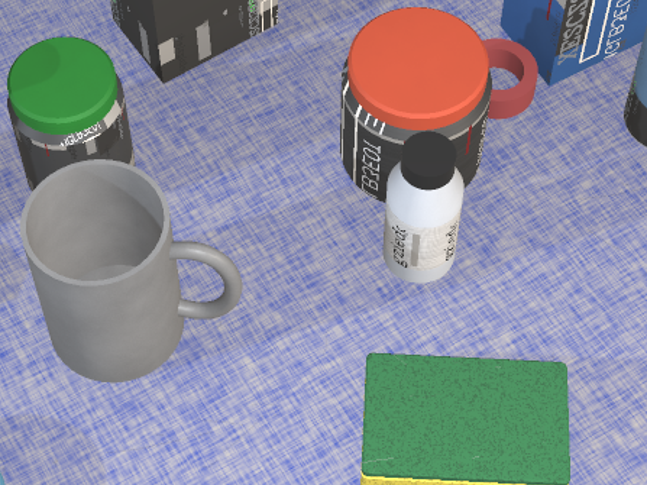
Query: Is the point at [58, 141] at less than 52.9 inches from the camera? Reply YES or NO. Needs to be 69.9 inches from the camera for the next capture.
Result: YES.
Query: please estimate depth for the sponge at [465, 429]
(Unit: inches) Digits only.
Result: 34.6
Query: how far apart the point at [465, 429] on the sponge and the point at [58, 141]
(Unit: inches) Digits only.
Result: 10.9
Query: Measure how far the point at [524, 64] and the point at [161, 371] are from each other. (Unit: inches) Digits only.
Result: 11.8
